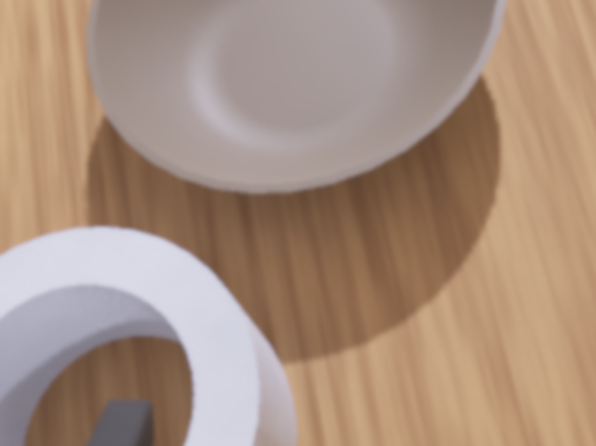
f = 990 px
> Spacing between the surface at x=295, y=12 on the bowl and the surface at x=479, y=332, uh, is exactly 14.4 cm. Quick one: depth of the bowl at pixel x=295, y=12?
38.1 cm
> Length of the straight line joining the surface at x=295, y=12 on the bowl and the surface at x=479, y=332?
14.4 cm
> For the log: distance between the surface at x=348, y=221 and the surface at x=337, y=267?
1.7 cm
